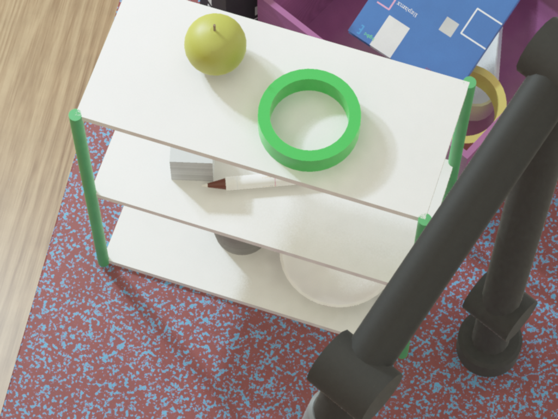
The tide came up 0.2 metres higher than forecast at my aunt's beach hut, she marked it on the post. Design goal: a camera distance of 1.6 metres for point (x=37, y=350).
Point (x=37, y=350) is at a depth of 2.3 metres.
